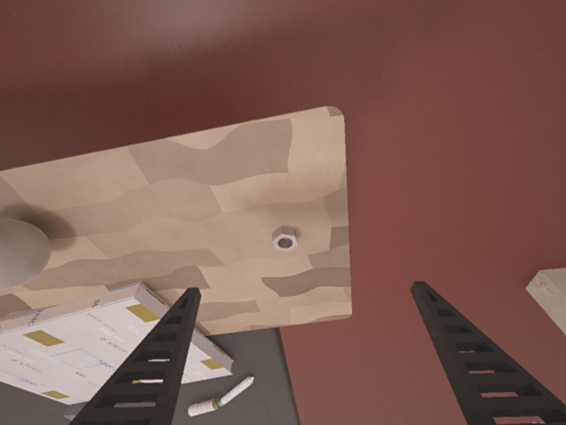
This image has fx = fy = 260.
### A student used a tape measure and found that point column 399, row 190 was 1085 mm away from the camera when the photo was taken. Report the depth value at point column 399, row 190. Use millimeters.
1085

